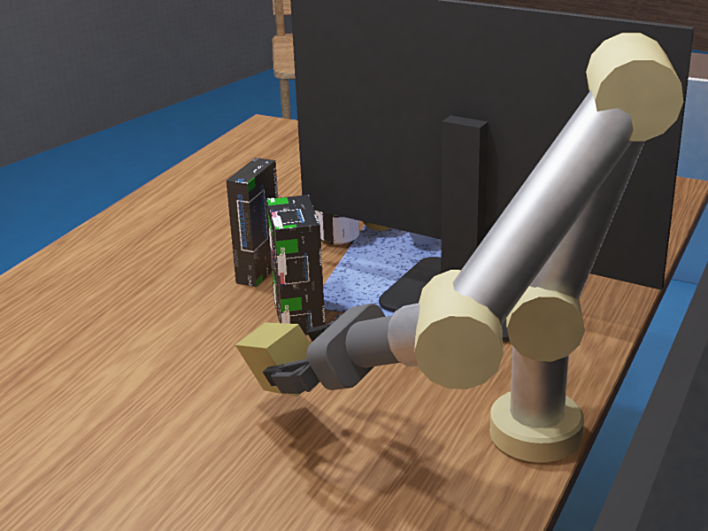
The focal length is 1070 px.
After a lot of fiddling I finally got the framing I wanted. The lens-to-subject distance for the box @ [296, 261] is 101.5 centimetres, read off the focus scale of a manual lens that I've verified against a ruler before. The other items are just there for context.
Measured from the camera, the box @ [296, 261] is 101.5 centimetres away.
